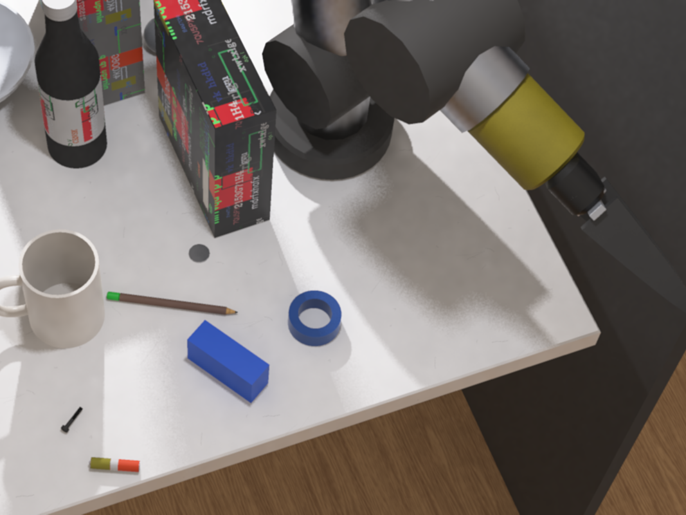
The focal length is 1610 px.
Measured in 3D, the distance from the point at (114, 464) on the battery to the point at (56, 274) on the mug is 0.2 m.
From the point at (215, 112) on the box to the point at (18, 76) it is 0.3 m.
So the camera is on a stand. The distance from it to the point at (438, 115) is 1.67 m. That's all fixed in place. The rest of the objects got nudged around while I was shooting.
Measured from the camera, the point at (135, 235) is 1.57 m away.
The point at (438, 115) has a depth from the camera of 1.67 m.
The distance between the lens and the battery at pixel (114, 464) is 1.44 m.
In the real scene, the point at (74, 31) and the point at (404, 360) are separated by 0.43 m, point to point.
